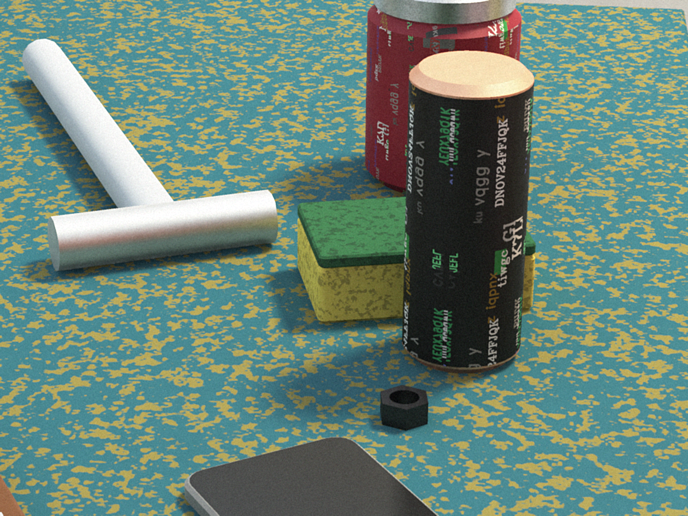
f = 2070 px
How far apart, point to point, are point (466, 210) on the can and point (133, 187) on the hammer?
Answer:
23cm
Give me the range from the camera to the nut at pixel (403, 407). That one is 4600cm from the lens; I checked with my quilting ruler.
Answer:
Roughly 86cm. The 4600cm figure must have the wrong number or unit.
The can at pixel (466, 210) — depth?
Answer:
87.5cm
